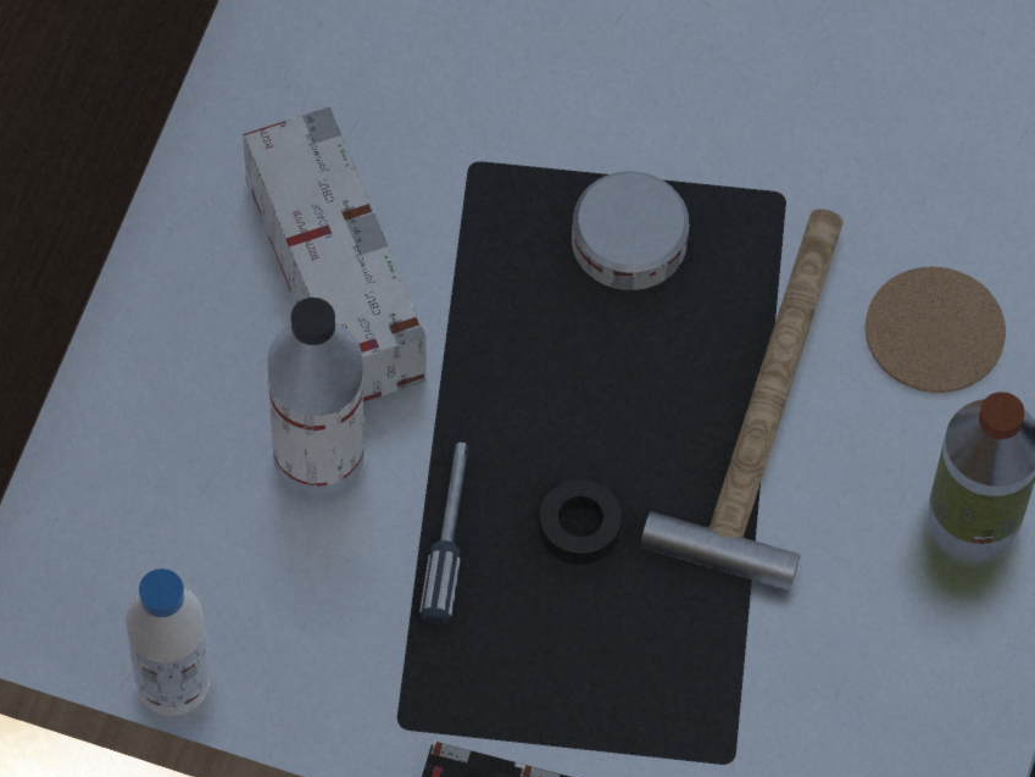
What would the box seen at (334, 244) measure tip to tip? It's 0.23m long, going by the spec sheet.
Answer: 0.23m.
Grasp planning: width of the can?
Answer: About 0.09m.
